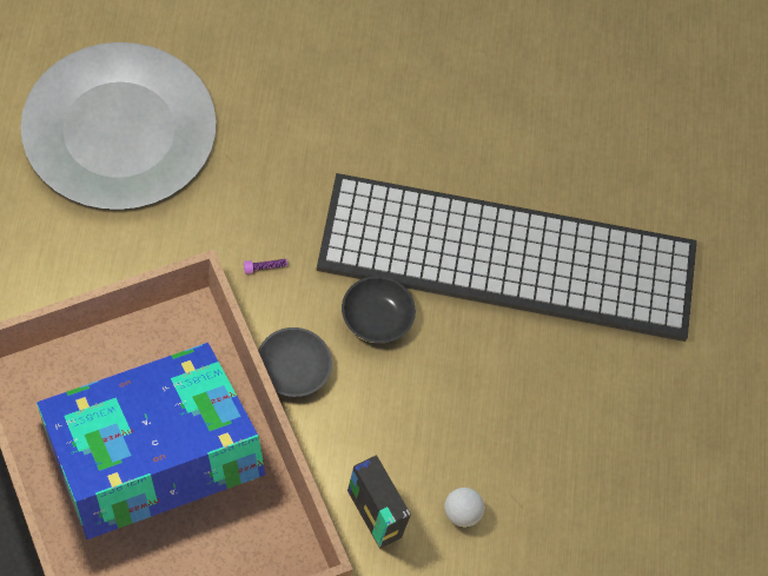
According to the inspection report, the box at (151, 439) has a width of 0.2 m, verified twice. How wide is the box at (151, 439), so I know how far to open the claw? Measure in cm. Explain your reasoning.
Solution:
Physical span = 20.0 cm, as given
There's nothing to calculate: the width is 20.0 cm.
